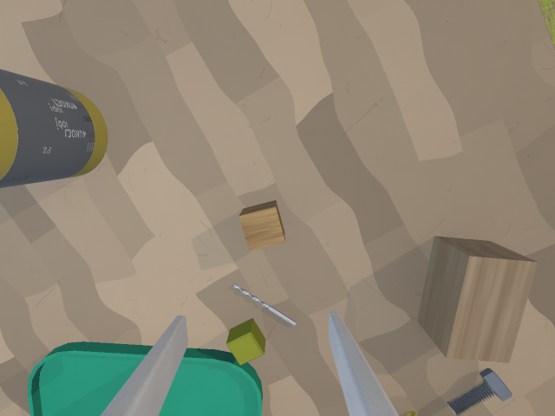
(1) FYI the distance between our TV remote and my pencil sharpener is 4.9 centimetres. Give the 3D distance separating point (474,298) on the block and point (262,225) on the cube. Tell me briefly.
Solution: Around 13.7 centimetres, point to point.
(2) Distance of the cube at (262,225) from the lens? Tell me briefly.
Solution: Looks like 19 centimetres.
